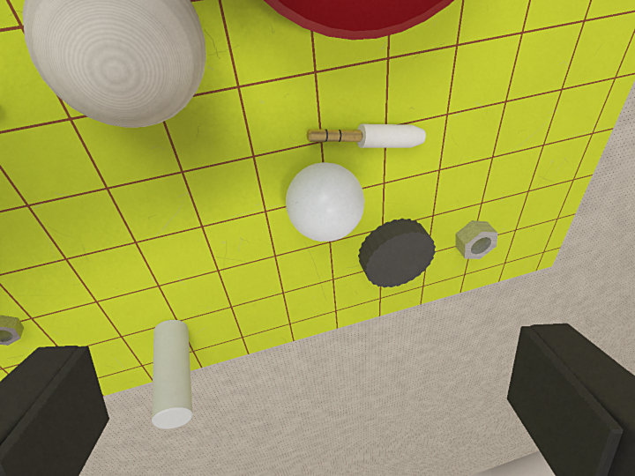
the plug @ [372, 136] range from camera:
22 cm.
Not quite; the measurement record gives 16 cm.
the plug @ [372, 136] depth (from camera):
16 cm.
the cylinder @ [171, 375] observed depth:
18 cm.
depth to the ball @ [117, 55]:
9 cm.
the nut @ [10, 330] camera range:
18 cm.
